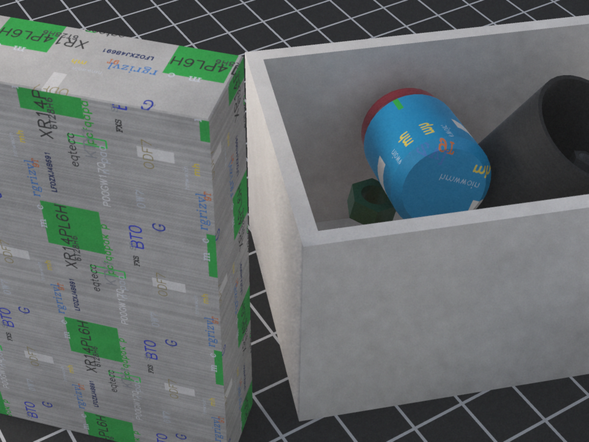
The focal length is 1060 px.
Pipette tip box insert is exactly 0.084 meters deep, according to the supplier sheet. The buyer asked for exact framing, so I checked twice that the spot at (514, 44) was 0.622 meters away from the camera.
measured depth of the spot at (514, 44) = 0.622 meters.
